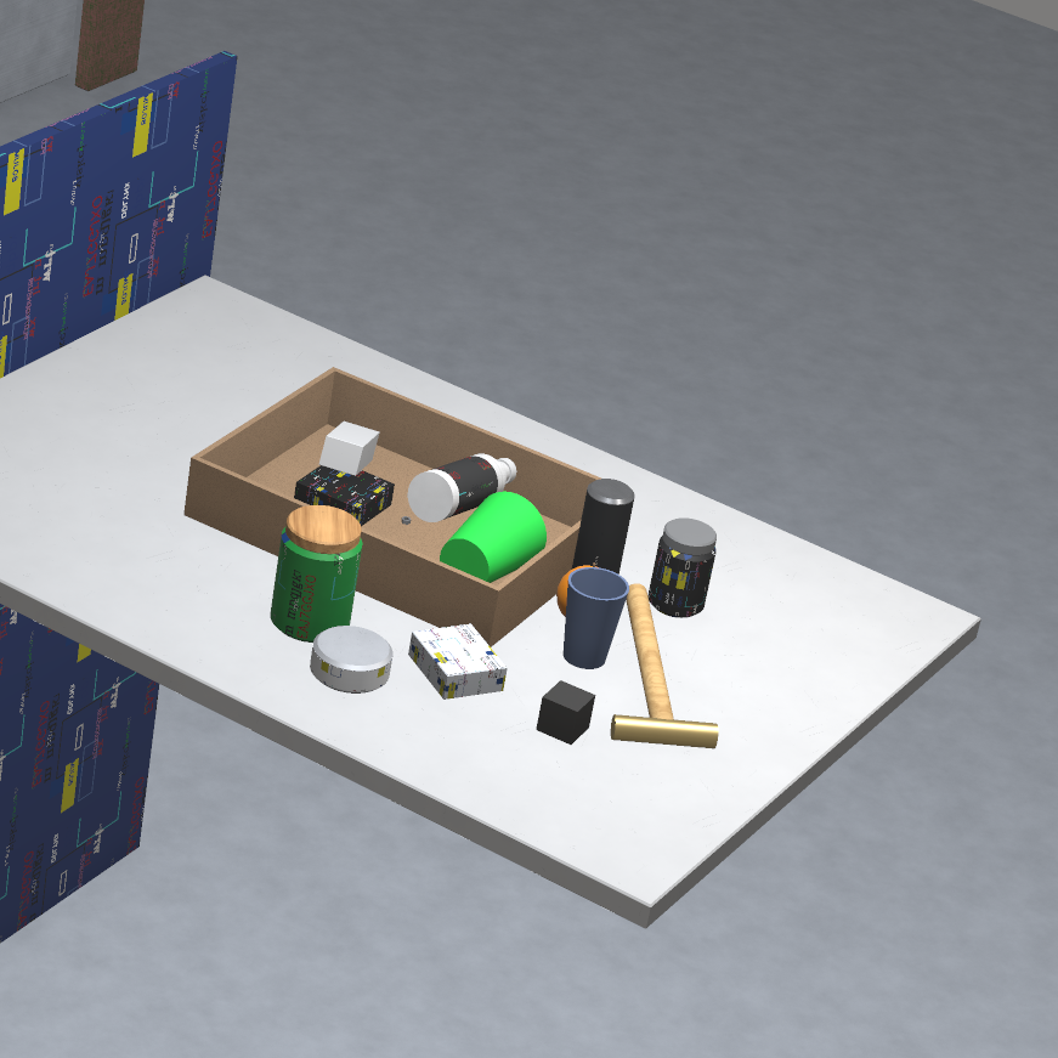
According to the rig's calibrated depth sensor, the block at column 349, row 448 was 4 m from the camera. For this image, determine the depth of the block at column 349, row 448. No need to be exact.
4 m
